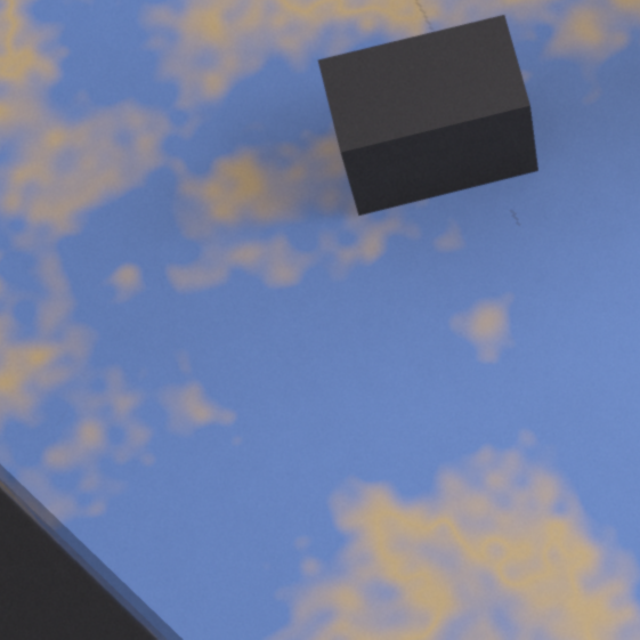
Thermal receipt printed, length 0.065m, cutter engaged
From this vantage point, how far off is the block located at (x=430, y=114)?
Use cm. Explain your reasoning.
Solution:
True size ~ 3.9 cm
Edge pixels: (337, 138), (525, 91)
Size in pixels = sqrt((525 - 337)**2 + (138 - 91)**2) = 194 px
Focal length ~ 2470 px
Distance = focal length * true size / size in pixels = 2470 * 3.9 / 194 = 49.7 cm
